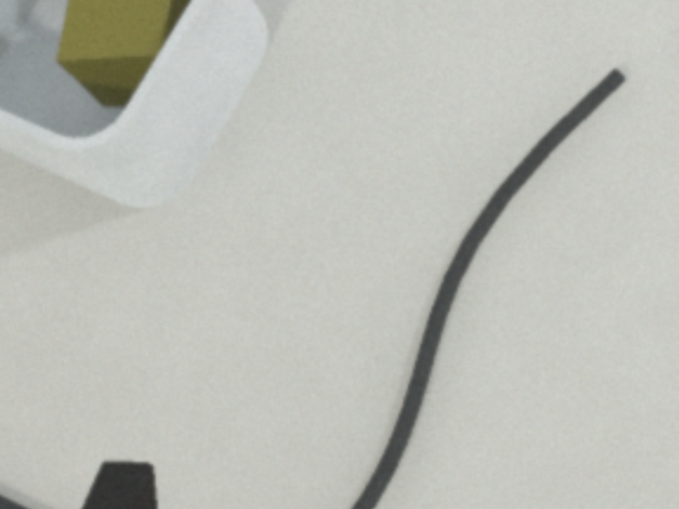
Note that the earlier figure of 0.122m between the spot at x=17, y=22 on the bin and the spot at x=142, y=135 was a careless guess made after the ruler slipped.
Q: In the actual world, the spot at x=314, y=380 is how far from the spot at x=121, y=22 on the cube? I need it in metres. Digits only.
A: 0.148
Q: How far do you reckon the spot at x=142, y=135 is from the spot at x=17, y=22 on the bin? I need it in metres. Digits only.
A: 0.117
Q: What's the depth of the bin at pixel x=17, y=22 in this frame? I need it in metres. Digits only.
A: 0.483
